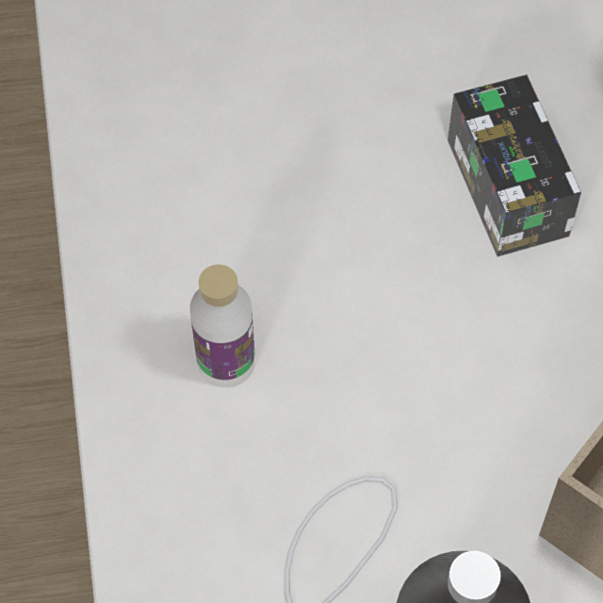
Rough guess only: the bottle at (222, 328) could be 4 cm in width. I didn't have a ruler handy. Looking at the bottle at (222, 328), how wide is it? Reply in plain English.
The bottle at (222, 328): about 5 cm.
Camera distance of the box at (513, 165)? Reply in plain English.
Maybe 141 cm.
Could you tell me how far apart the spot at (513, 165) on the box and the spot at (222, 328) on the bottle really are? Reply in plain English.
29 cm
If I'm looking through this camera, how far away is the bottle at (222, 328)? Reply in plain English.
The depth is 130 cm.
